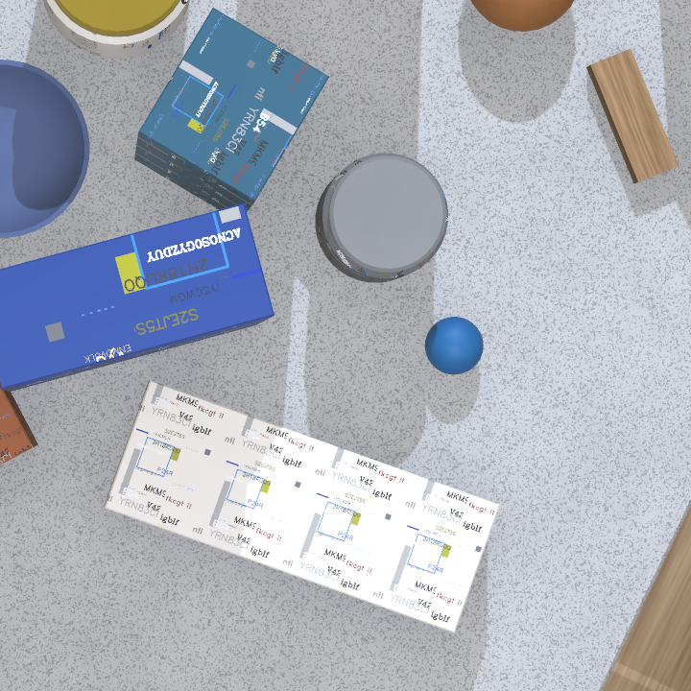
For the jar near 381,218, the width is 0.08 m.
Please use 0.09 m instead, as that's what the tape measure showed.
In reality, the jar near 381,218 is 0.09 m wide.
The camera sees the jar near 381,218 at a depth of 2.38 m.
